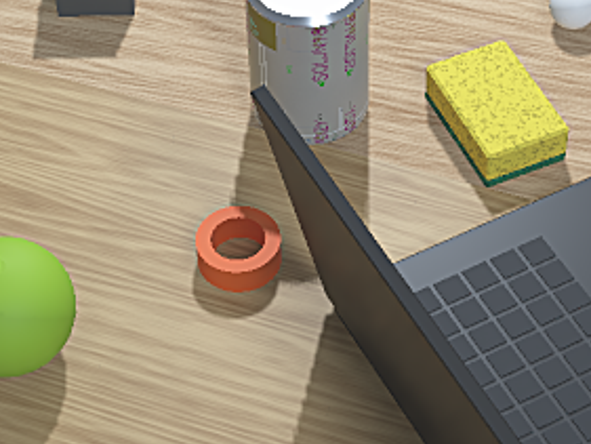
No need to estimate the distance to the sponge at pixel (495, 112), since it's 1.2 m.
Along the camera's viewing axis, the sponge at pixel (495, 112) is 1.2 m out.
